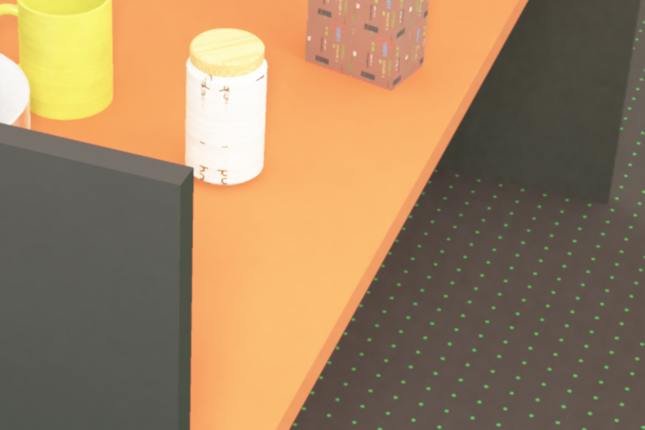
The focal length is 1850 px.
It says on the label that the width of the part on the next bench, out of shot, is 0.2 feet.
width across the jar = 0.2 feet
